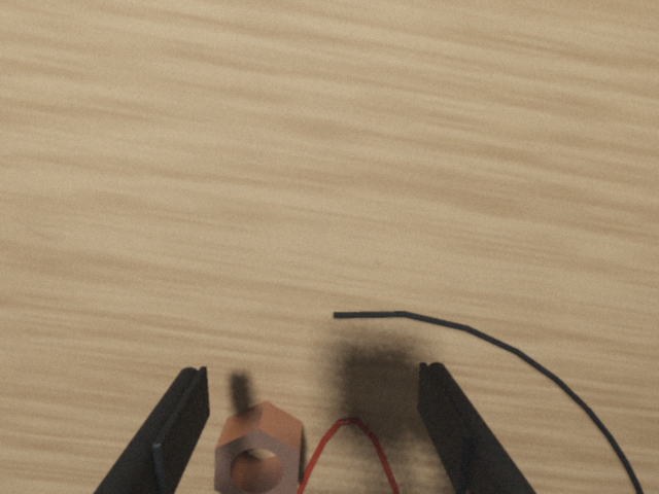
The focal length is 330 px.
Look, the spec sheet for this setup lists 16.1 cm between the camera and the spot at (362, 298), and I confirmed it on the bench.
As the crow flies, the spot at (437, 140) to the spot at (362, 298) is 8 cm.
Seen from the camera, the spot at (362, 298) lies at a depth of 16.1 cm.
